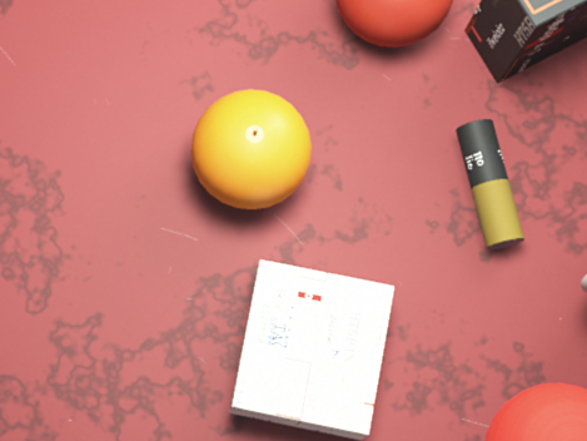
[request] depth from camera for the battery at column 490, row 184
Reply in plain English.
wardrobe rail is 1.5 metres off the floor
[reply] That's 0.928 metres.
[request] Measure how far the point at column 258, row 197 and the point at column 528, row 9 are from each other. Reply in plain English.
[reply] roughly 0.17 metres
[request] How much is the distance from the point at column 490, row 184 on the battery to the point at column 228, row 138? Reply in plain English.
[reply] About 0.151 metres.
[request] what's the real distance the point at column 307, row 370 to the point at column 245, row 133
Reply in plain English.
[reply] Close to 0.13 metres.
